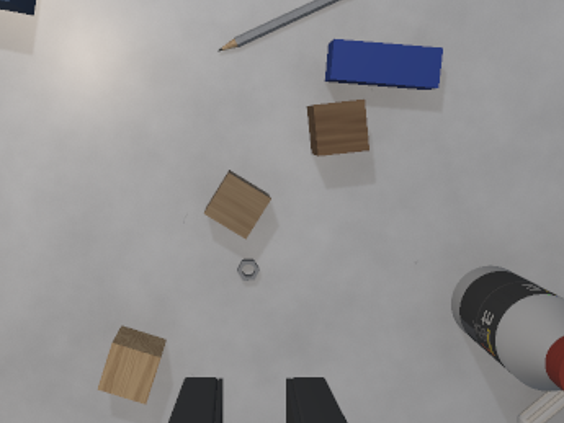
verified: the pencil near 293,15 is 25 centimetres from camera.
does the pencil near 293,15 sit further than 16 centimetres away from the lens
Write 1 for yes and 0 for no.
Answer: 1
